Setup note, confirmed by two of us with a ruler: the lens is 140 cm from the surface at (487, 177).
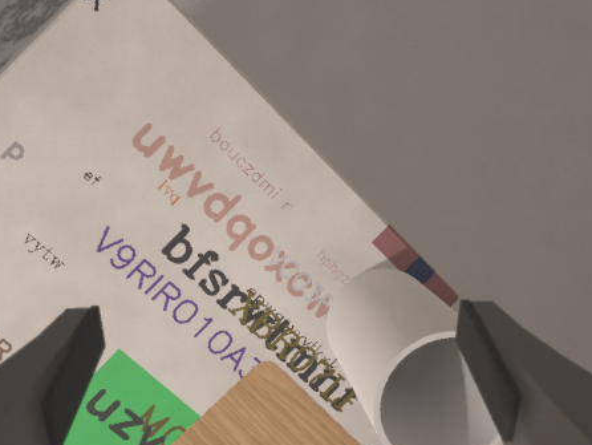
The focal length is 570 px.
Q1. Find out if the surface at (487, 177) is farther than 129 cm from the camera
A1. Yes.

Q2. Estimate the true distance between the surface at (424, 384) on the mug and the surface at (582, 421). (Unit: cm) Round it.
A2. The distance from the surface at (424, 384) on the mug to the surface at (582, 421) is 32 cm.

